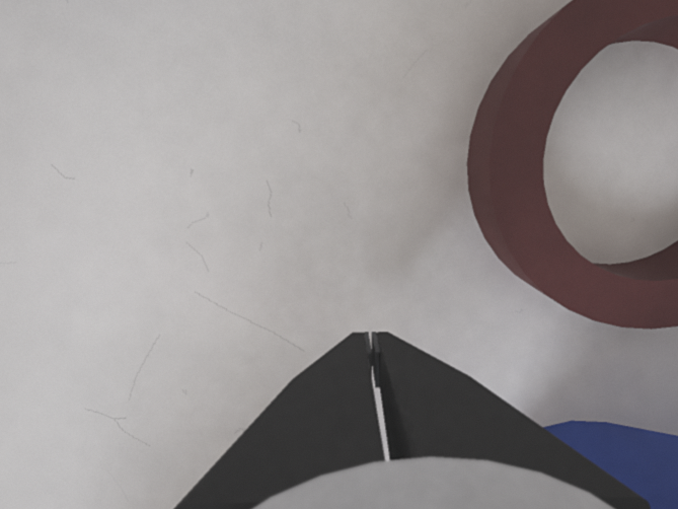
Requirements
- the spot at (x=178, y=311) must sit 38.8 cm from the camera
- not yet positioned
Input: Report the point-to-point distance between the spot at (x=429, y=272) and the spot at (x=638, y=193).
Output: 7.9 cm
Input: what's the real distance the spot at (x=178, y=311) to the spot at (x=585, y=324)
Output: 15.7 cm
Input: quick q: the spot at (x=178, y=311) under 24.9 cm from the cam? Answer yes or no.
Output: yes
